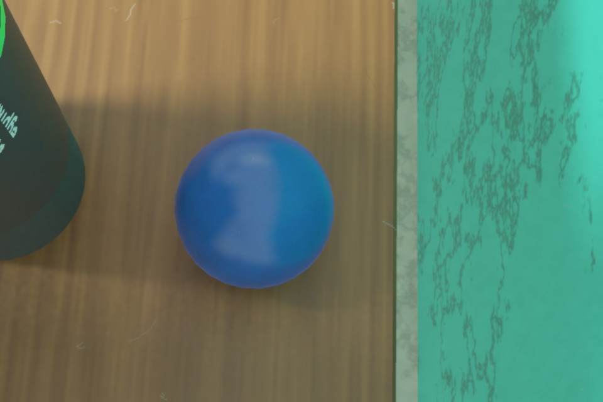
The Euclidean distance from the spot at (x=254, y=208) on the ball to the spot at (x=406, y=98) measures 0.948 m.
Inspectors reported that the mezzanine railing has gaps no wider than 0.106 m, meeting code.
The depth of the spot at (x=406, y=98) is 1.265 m.
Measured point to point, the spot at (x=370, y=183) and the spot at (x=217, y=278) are 0.092 m apart.
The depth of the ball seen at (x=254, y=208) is 0.343 m.
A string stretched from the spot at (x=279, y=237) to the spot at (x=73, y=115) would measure 0.133 m.
